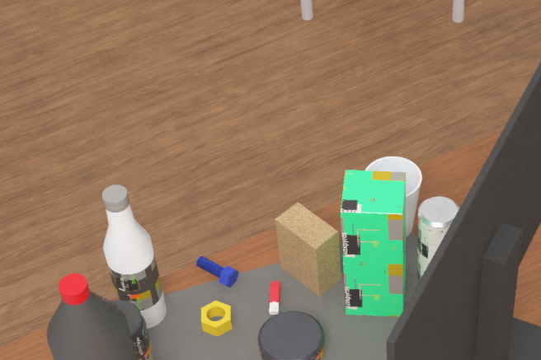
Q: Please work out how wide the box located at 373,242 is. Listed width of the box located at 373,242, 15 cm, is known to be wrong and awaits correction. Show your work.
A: Distance ≈ 157.5 cm
Edges: (342, 243), (405, 243)
Size in pixels = 405 − 342 = 63 px
Focal length ≈ 1290 px
Real size = distance × size in pixels ÷ focal length = 157.5 × 63 ÷ 1290 = 7.7 cm
